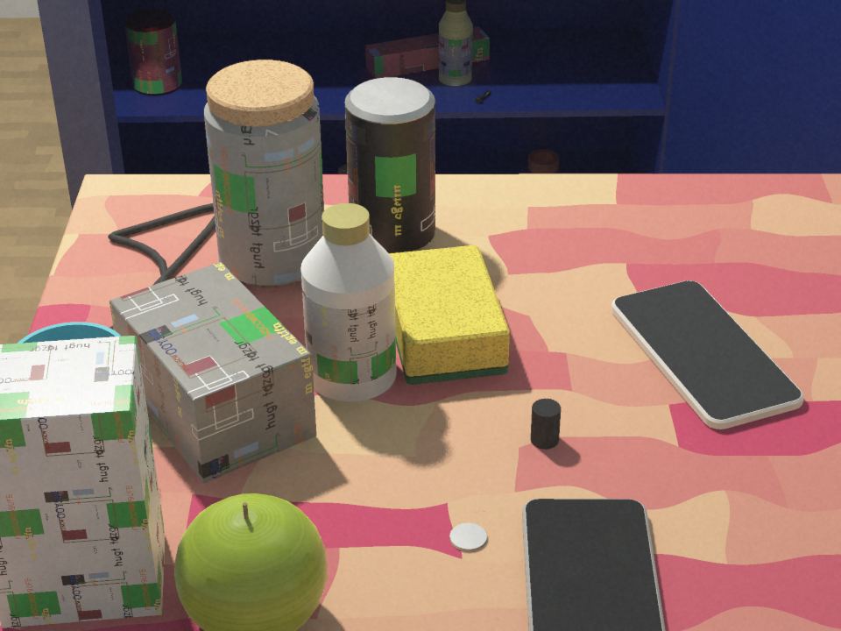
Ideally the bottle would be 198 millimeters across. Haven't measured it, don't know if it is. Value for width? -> About 59 millimeters.
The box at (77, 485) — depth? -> About 809 millimeters.
